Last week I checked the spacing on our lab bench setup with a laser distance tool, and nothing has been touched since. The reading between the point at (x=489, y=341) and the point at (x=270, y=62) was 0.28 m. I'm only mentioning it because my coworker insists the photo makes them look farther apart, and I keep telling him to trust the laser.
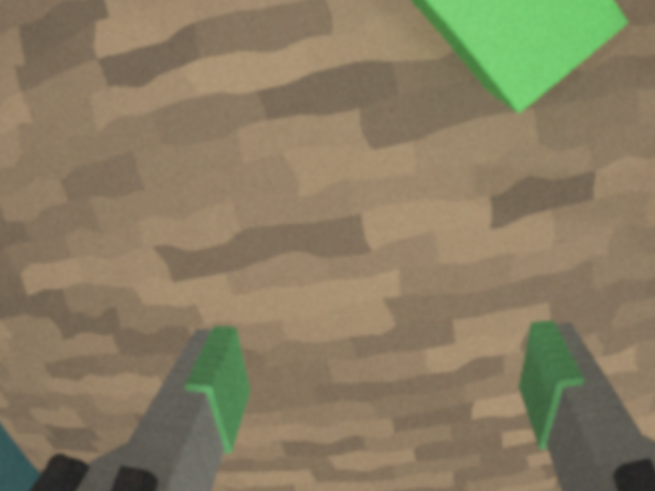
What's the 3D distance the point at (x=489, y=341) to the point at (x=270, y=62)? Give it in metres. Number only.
0.28
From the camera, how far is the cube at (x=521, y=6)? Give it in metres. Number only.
0.197
